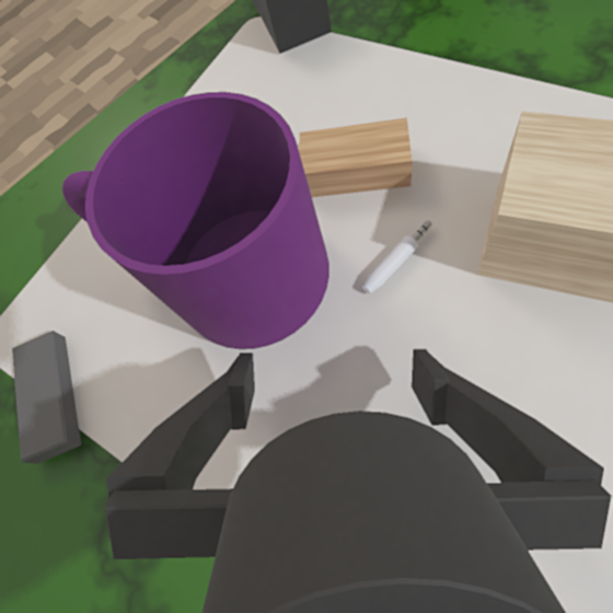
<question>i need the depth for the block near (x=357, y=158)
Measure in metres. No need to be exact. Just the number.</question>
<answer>0.22</answer>
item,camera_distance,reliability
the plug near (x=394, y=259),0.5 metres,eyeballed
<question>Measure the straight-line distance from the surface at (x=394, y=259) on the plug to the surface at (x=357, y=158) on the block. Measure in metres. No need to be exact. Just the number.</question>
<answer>0.06</answer>
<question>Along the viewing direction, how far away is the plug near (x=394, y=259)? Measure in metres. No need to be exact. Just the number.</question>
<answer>0.21</answer>
